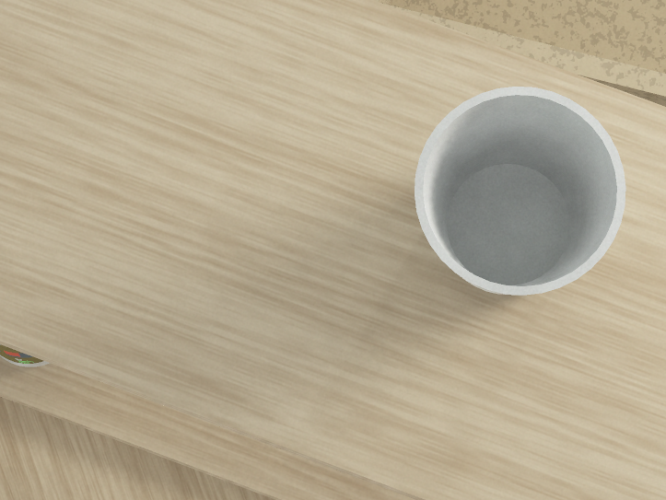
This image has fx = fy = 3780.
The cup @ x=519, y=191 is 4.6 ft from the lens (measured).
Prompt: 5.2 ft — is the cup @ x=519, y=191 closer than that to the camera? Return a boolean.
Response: True

